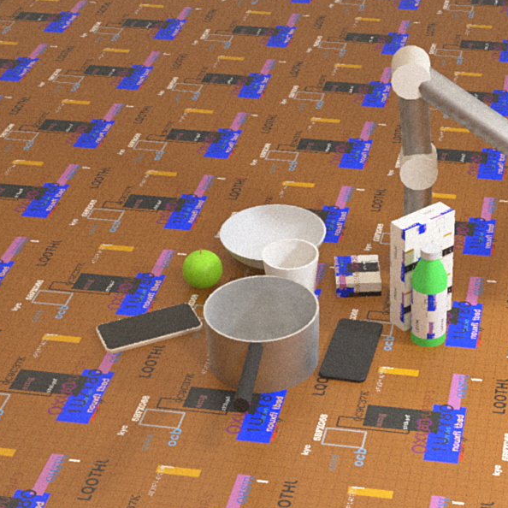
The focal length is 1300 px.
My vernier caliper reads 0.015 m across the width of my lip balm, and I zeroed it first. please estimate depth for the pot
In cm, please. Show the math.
True size ≈ 16.0 cm
Edges: (208, 349), (318, 336)
Size in the image = √((318 − 208)² + (349 − 336)²) = 111 px
Depth = focal length × true size ÷ size in the image = 1300 × 16.0 ÷ 111 = 187.4 cm
